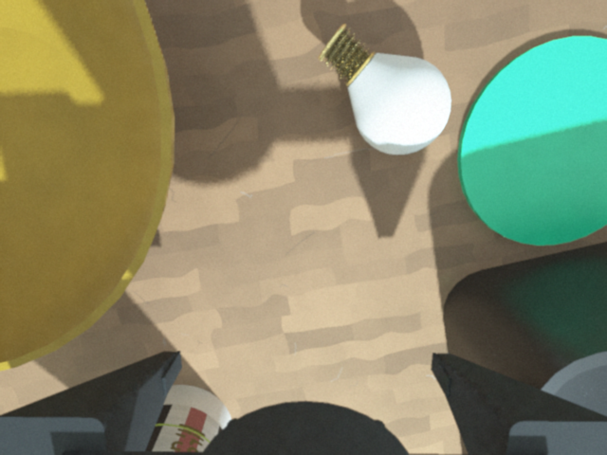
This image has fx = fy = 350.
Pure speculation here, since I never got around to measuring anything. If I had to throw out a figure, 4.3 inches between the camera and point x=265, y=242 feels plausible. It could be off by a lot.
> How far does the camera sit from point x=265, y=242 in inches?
Roughly 7.2 inches.
